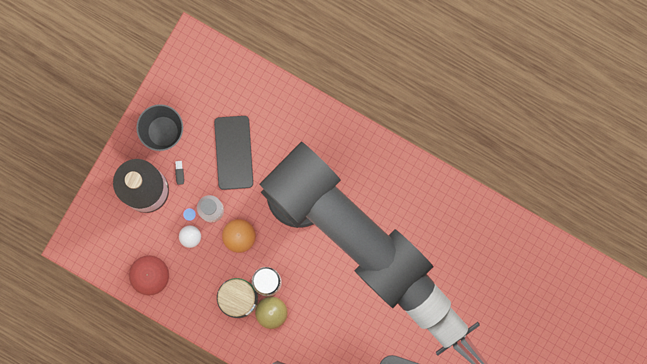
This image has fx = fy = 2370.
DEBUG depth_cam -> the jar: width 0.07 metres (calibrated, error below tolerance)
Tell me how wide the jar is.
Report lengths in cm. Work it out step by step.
Actual size = 7.0 cm (your figure)
There's nothing to calculate: the width is 7.0 cm.
